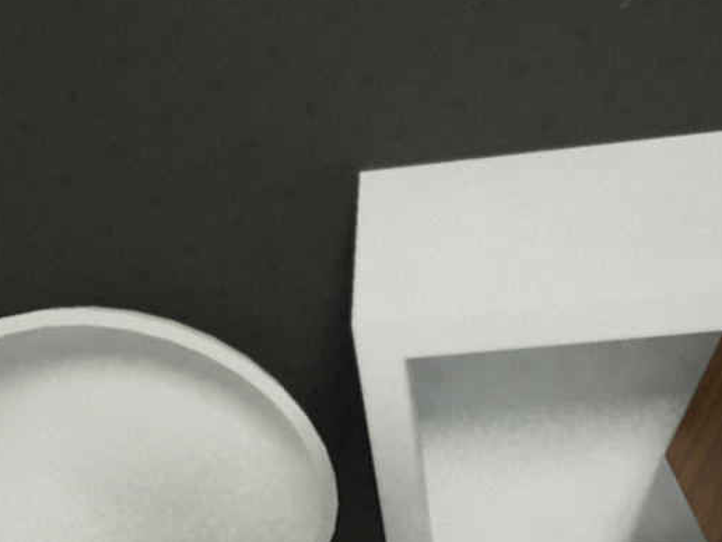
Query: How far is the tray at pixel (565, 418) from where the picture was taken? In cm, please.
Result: 15.1
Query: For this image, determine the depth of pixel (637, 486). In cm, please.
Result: 16
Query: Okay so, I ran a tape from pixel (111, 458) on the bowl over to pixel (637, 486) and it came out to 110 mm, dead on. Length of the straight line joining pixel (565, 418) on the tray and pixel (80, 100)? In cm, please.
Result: 10.7
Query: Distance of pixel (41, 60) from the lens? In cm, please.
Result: 11.1
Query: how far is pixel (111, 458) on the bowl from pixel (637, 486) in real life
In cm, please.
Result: 11
